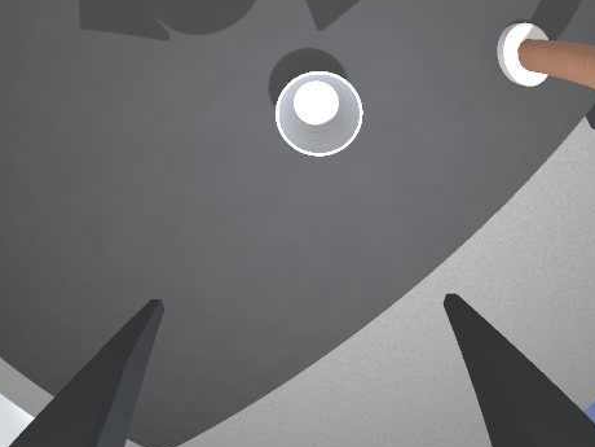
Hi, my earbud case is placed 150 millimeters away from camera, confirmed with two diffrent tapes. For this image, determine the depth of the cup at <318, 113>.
roughly 419 millimeters
